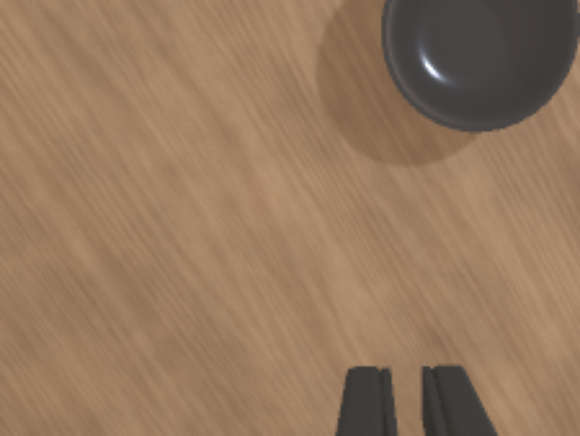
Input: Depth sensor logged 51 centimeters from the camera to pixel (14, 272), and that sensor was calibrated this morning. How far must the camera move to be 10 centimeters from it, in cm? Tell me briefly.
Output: Going by the figure you gave, it's 41 centimeters.
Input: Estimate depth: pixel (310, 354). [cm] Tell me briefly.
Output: The camera sees pixel (310, 354) at a depth of 51.3 centimeters.
